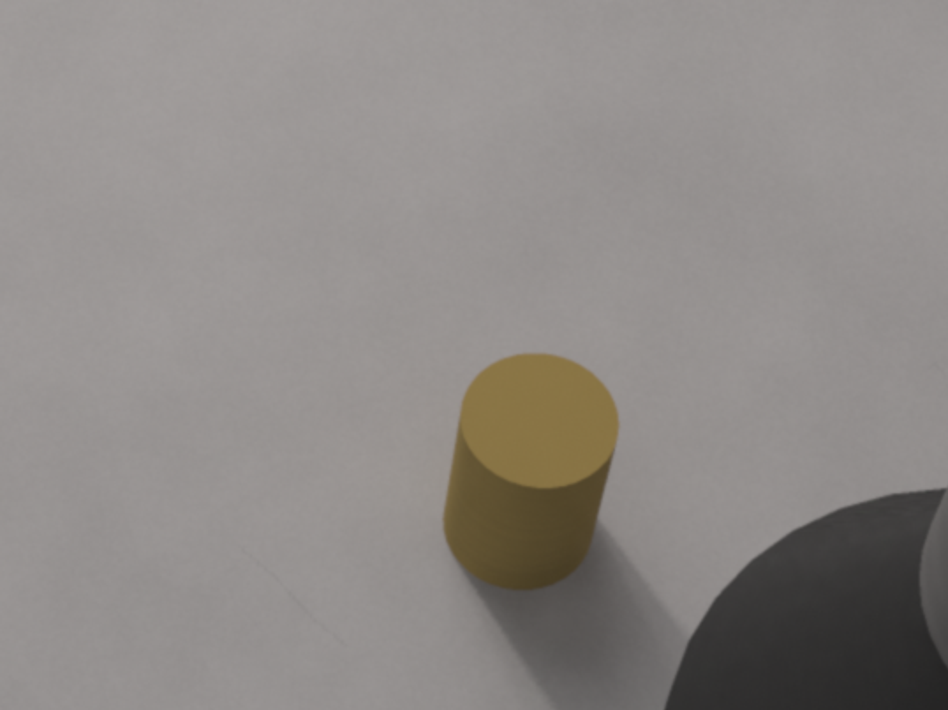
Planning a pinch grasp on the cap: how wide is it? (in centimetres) 2 centimeters
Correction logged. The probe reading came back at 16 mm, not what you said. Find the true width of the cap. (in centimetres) 1.6 centimeters
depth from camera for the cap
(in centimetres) 32.6 centimeters
